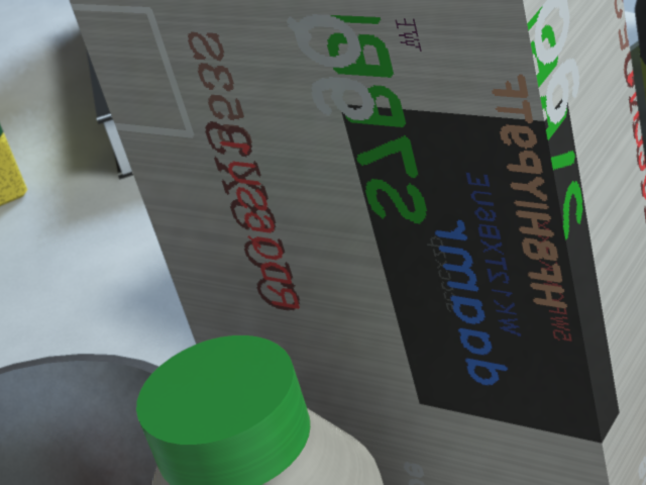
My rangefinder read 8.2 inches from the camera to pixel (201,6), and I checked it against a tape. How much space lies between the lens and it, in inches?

8.2 inches

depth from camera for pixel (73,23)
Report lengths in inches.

20.9 inches

